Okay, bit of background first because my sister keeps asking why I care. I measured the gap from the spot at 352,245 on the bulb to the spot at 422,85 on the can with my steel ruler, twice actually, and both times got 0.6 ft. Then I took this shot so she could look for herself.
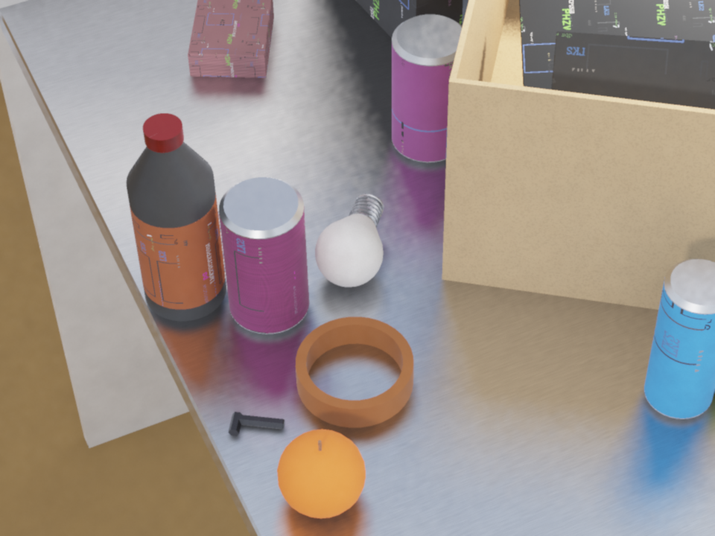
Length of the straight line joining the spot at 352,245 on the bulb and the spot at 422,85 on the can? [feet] 0.6 ft
